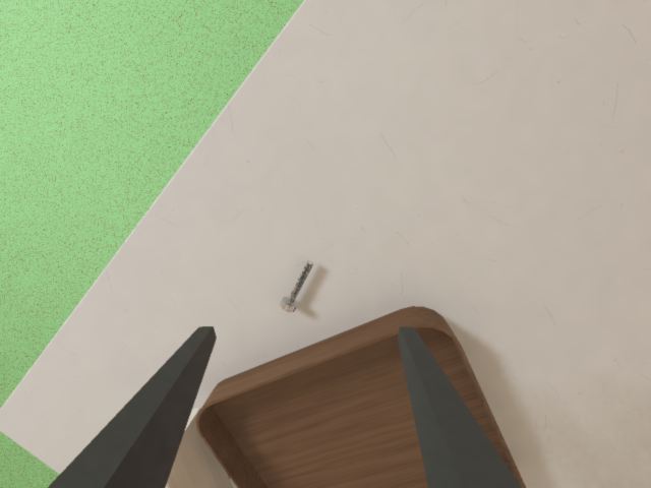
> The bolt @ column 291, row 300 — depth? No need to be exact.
Somewhere near 0.23 m.
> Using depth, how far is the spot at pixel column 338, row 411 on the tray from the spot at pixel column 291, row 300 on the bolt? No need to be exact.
0.12 m
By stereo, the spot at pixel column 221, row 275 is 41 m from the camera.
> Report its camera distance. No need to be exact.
I think there's been a mix-up: it looks like 0.24 m, not 41 m.
